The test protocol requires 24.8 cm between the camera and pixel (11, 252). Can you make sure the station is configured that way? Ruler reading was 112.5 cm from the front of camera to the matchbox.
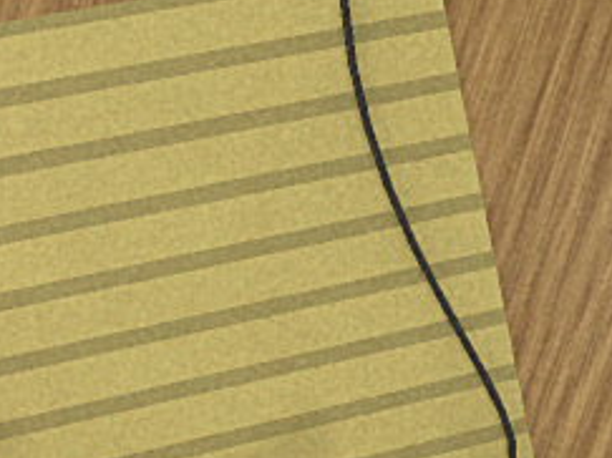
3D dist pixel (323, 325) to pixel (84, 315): 8.1 cm
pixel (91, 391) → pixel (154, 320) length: 3.3 cm
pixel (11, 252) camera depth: 21.6 cm
